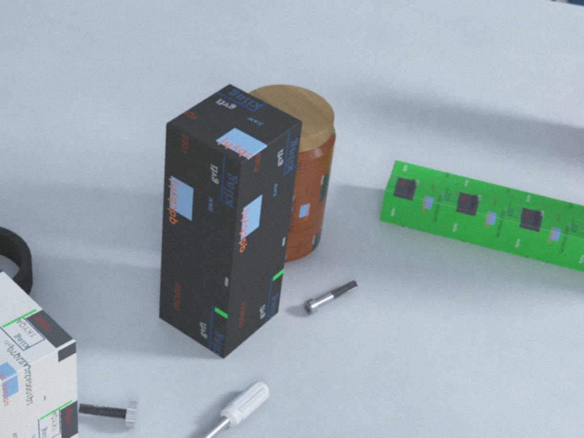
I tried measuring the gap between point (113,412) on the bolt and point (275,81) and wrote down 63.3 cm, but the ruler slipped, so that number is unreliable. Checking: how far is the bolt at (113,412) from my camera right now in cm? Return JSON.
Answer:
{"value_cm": 85.6}
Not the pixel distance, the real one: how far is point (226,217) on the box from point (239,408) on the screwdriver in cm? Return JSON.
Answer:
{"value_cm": 14.2}
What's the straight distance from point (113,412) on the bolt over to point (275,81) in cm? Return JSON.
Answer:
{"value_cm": 47.6}
